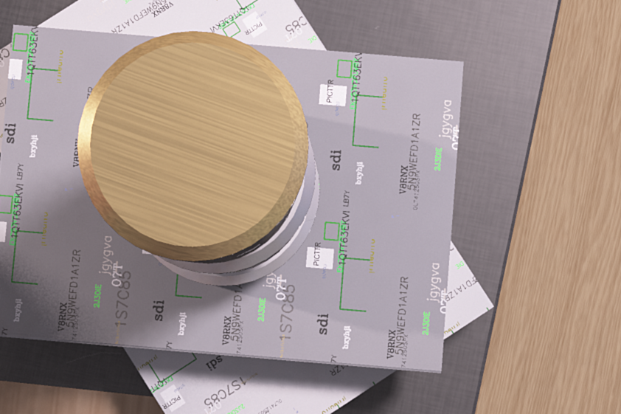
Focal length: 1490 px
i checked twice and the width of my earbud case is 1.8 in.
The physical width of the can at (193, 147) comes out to 2.6 in.
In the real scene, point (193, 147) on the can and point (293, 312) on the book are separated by 10.8 in, point to point.
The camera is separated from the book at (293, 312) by 26.9 in.
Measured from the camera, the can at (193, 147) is 16.5 in away.
